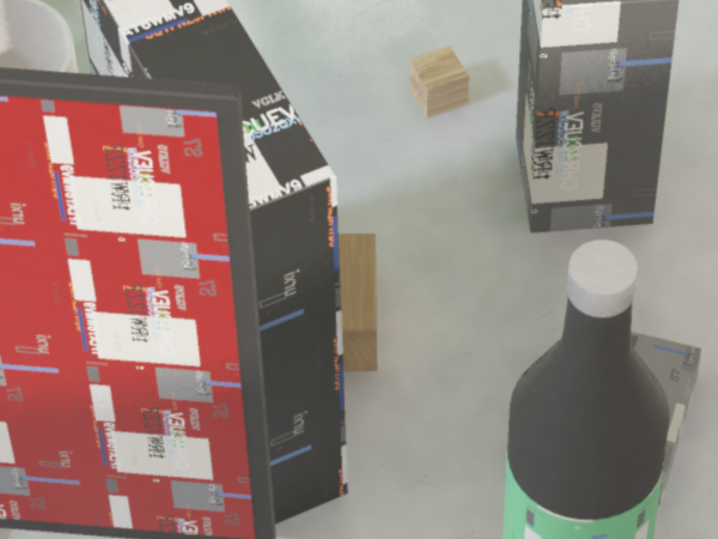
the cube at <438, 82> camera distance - 63.6 in
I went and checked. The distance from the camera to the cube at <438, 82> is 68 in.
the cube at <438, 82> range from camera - 68 in
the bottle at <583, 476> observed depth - 53.1 in
